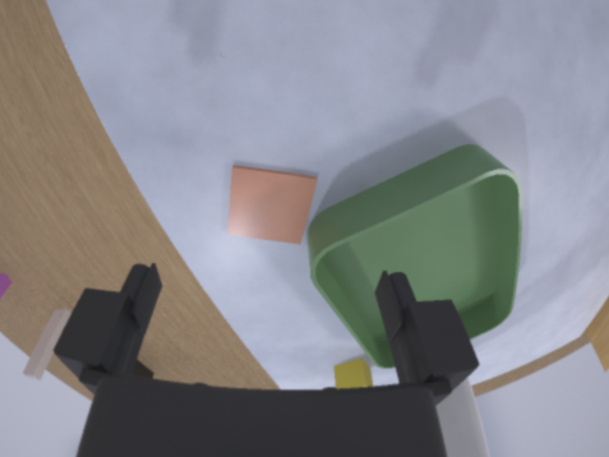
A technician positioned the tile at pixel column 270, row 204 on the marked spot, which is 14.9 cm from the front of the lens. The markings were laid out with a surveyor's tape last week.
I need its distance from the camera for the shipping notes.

14.9 cm

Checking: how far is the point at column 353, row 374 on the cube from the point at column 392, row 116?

22.5 cm

